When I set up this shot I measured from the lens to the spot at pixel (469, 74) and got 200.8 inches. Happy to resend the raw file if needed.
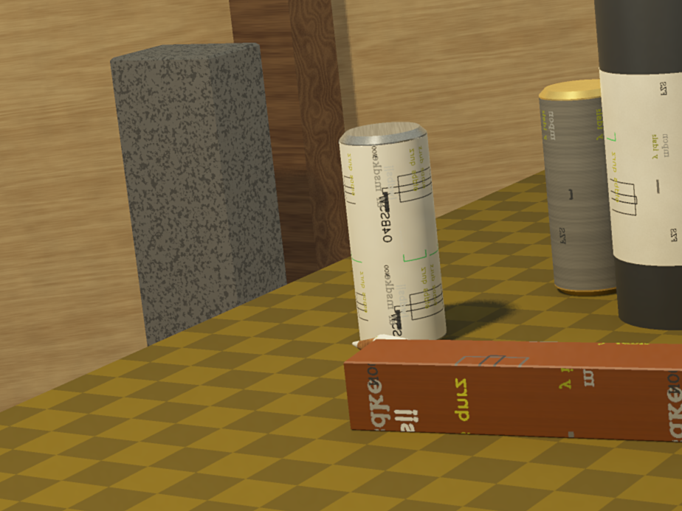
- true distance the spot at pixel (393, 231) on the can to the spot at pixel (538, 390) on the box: 10.6 inches
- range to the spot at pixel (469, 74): 200.8 inches
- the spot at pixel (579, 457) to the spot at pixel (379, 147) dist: 14.1 inches
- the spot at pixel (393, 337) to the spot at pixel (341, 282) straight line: 11.9 inches
